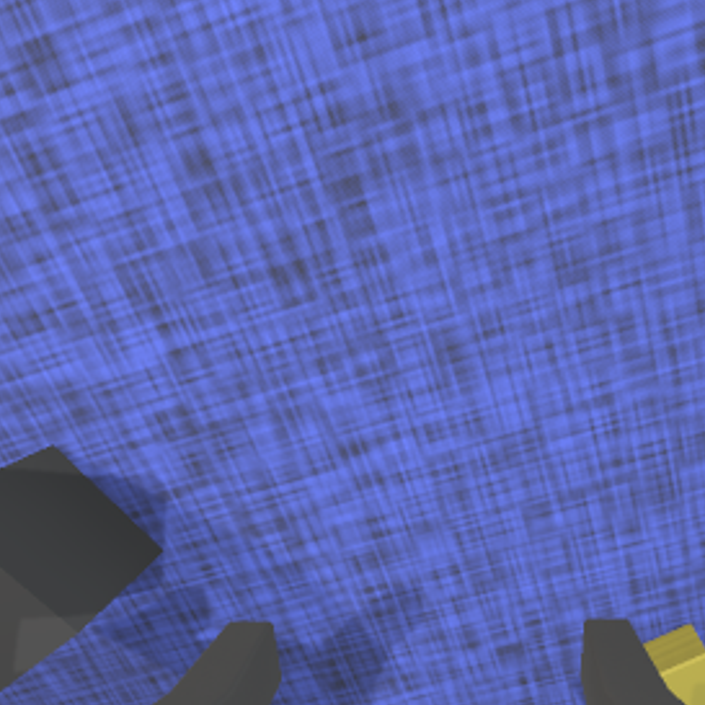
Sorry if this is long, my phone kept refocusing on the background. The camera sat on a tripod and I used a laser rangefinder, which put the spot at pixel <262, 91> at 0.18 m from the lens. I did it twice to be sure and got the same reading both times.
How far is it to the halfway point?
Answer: 0.09 m
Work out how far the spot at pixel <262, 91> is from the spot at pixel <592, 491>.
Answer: 0.14 m
